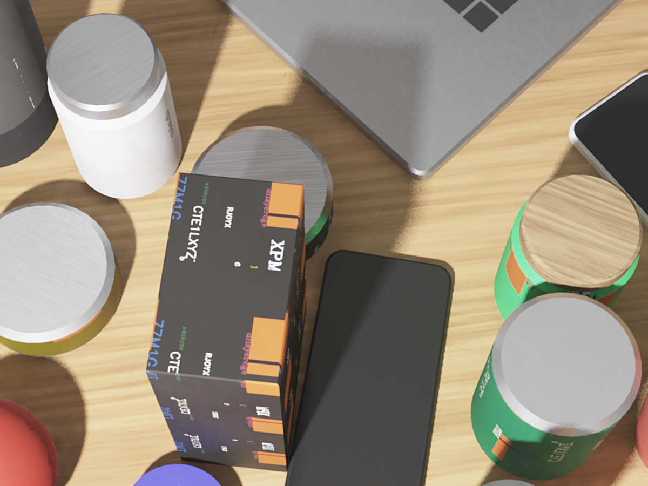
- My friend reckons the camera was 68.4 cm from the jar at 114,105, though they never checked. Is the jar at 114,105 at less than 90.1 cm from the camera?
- yes
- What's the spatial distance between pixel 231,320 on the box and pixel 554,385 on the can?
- about 16.8 cm
